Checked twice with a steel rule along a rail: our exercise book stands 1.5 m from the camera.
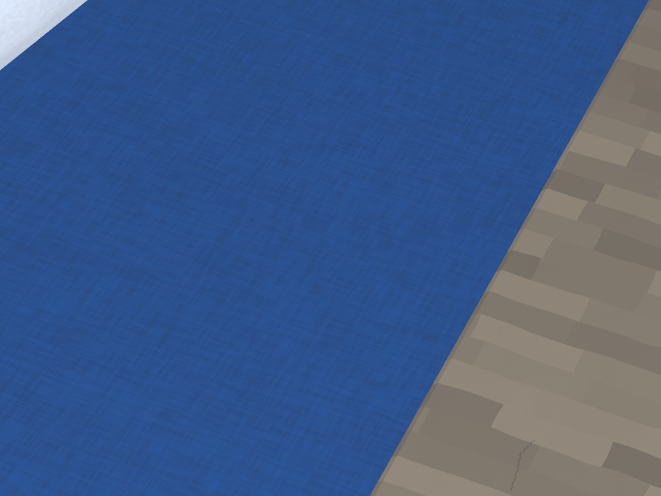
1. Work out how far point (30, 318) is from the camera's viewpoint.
2 m
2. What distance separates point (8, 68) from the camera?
2.25 m
